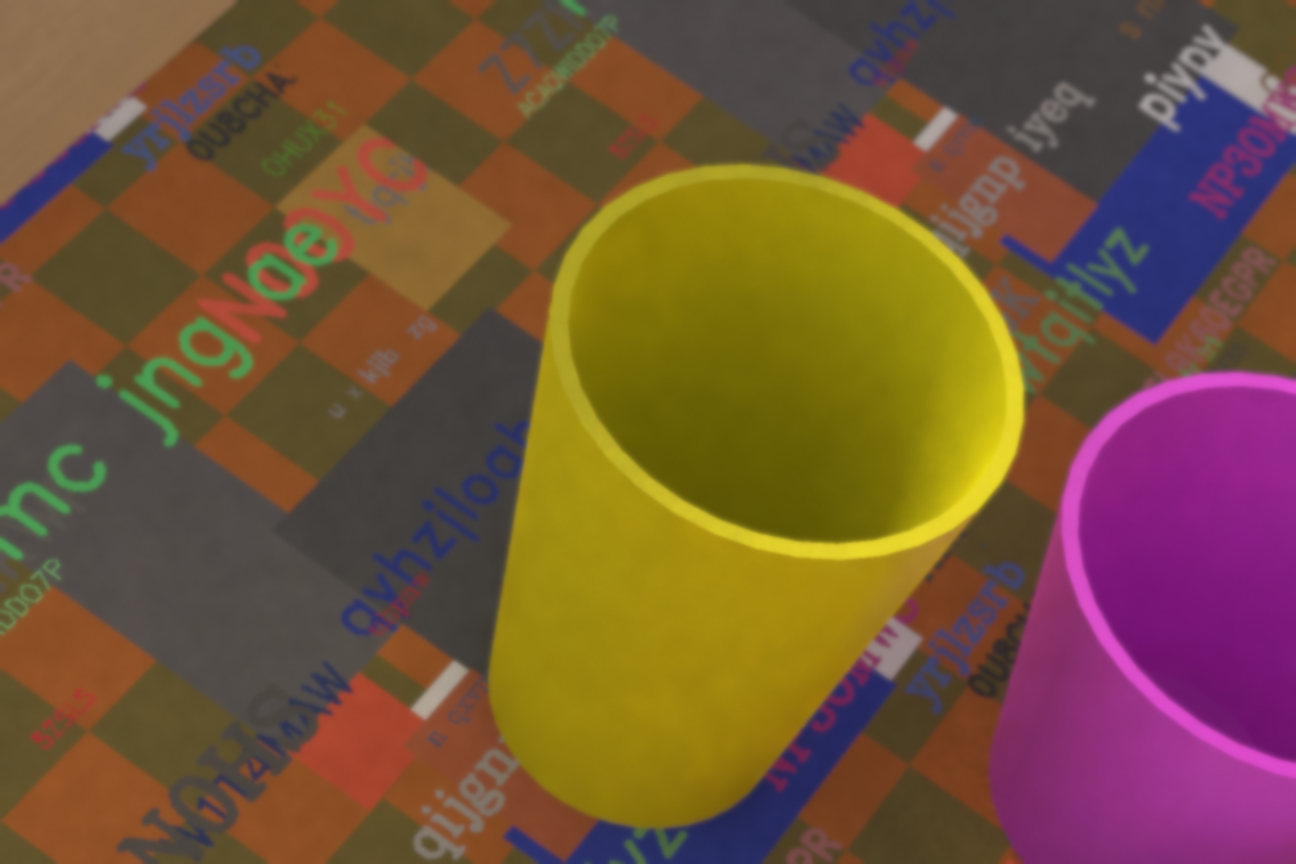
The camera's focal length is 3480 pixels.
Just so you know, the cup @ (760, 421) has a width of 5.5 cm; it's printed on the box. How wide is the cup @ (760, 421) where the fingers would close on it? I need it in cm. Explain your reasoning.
Actual span = 5.5 cm, as given
No estimate is needed, so the answer is 5.5 cm.
